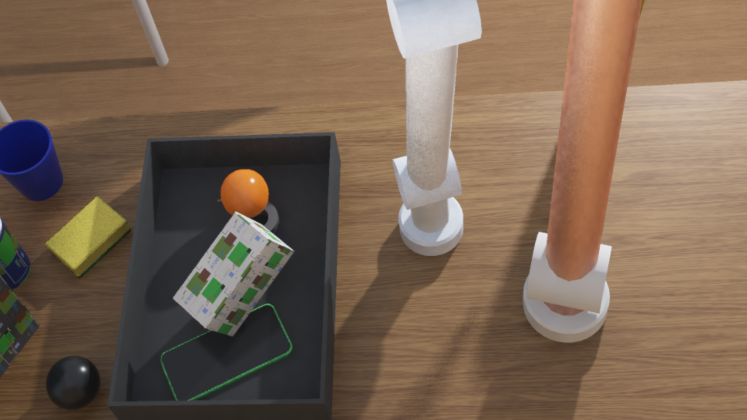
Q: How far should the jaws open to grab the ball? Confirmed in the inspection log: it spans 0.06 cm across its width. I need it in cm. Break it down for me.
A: 0.06 cm can't be right, so I'll go by the picture.
Depth: about 141.6 cm
Edge pixels: (53, 402), (92, 363)
Apparent size = sqrt((92 - 53)^2 + (402 - 363)^2) = 55 px
Focal length: about 1150 px
Actual size = depth * apparent size / focal length = 141.6 * 55 / 1150 = 6.8 cm
